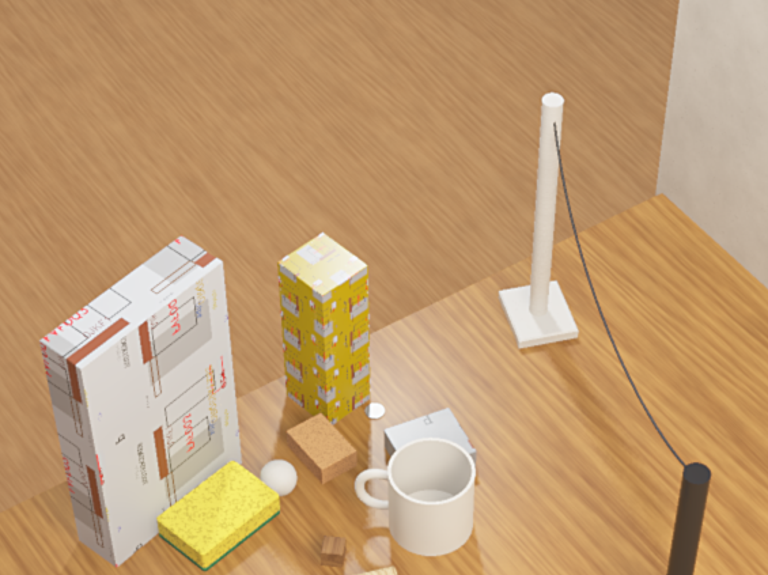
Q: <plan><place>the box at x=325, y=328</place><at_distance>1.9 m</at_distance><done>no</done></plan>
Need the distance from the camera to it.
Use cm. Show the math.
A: Physical size ~ 9.5 cm
Endpoints: (282, 330), (369, 327)
Size in pixels = sqrt((369 - 282)**2 + (330 - 327)**2) = 87 px
Focal length ~ 2070 px
Depth = focal length * physical size / size in pixels = 2070 * 9.5 / 87 = 226.0 cm
